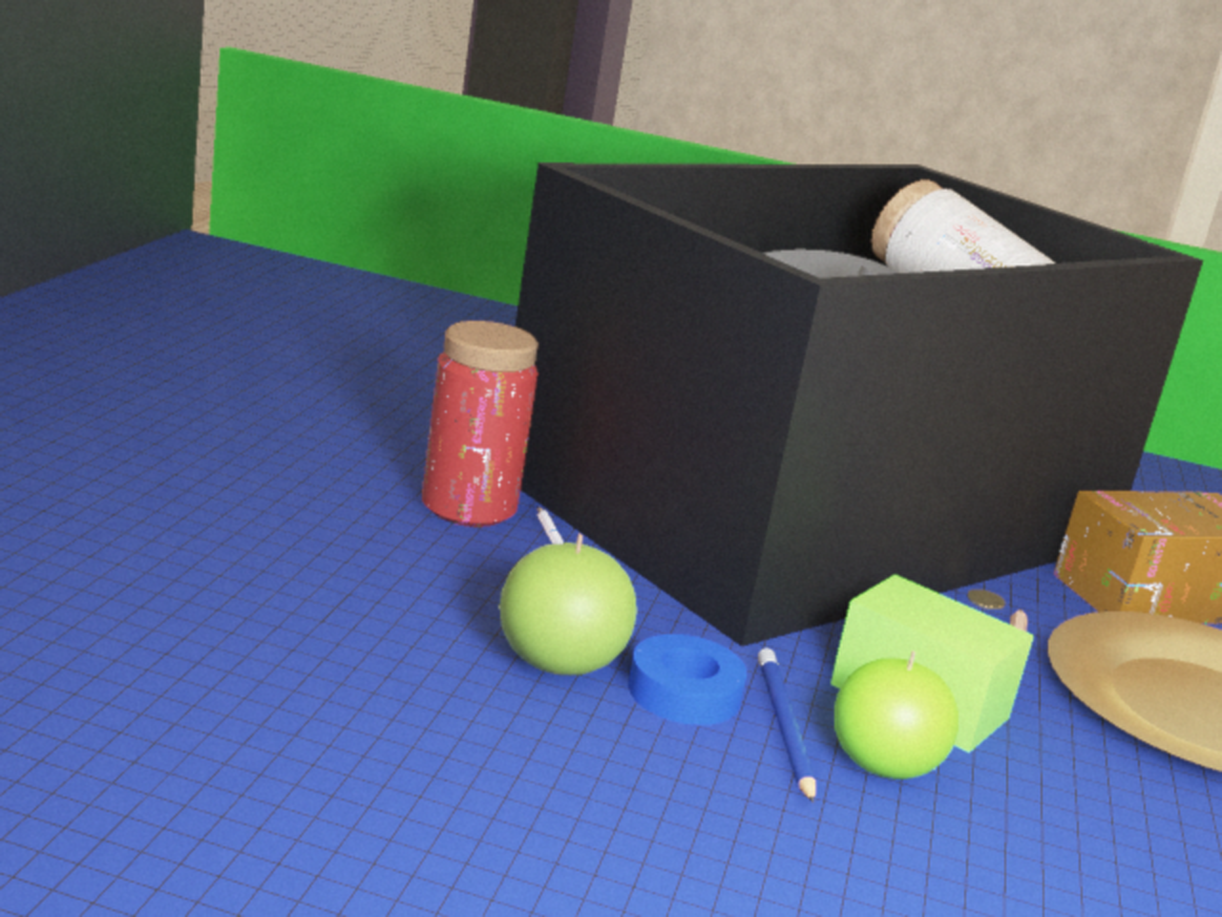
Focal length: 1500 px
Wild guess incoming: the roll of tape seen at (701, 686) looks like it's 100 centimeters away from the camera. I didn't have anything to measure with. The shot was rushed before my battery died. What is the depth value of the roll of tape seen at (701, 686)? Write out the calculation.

Physical span ≈ 5.8 cm
Edge pixels: (632, 668), (741, 690)
Span in pixels = √((741 - 632)² + (690 - 668)²) = 111 px
Depth = focal length × physical span / span in pixels = 1500 × 5.8 / 111 = 78.4 cm
